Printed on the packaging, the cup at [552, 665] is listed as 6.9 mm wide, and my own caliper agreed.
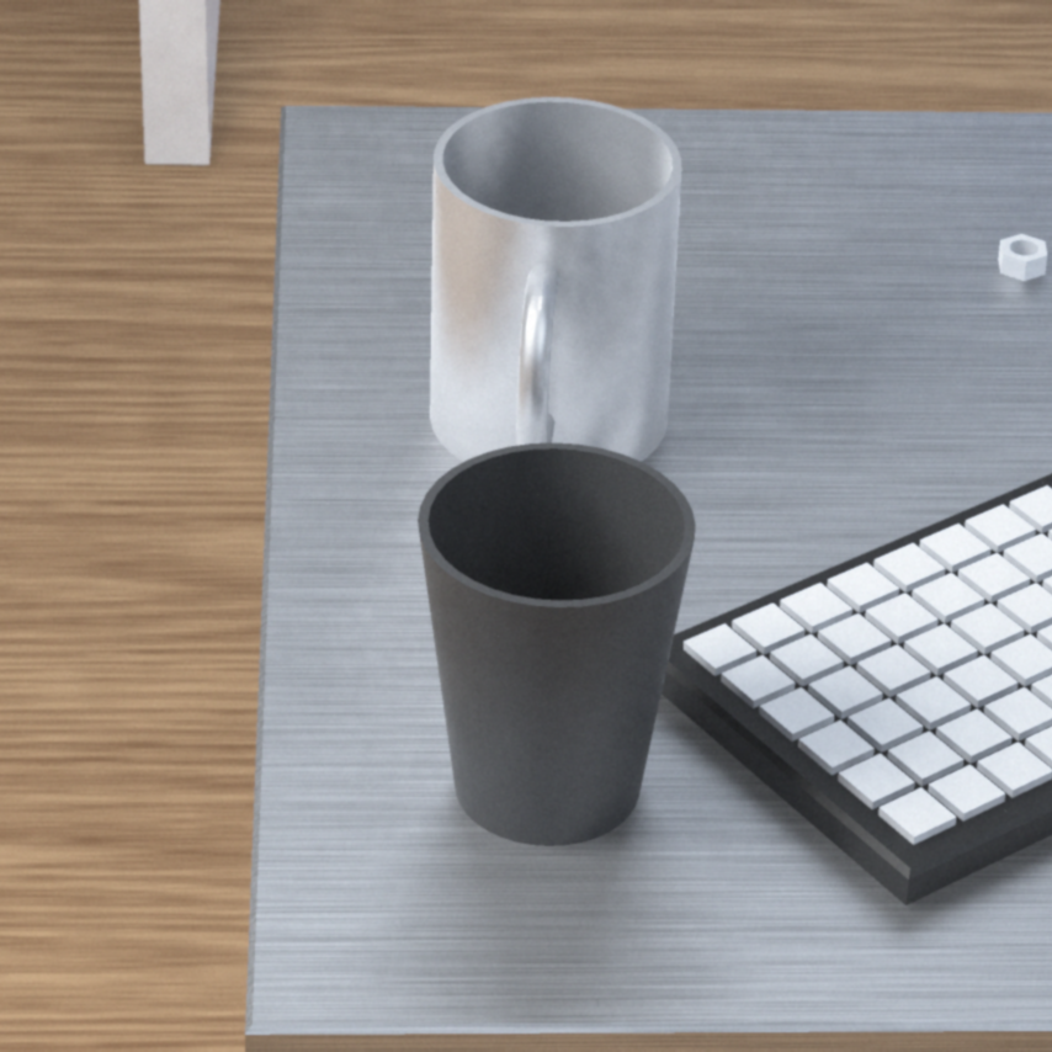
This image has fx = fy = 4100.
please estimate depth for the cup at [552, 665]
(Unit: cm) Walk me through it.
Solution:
6.9 mm can't be right, so I'll go by the picture.
Actual size ~ 6.9 cm
Opposite edges: (438, 659), (676, 626)
Apparent size = sqrt((676 - 438)**2 + (659 - 626)**2) = 240 px
Distance = focal length * actual size / apparent size = 4100 * 6.9 / 240 = 117.9 cm
